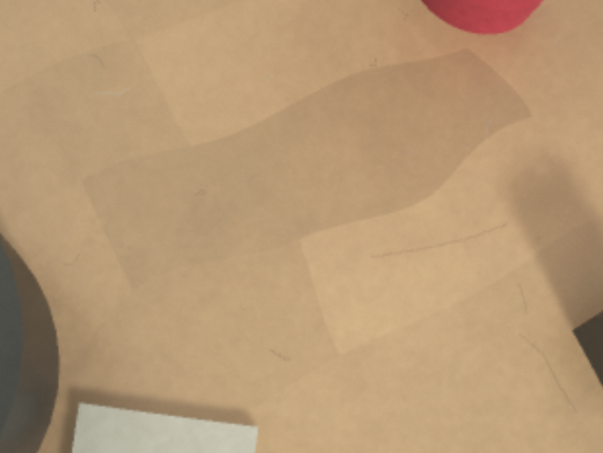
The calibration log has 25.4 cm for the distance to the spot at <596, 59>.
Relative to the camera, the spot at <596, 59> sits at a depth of 25.4 cm.
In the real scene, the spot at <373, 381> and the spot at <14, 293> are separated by 9.7 cm, point to point.
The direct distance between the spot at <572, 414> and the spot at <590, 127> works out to 8.8 cm.
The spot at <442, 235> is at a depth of 23.1 cm.
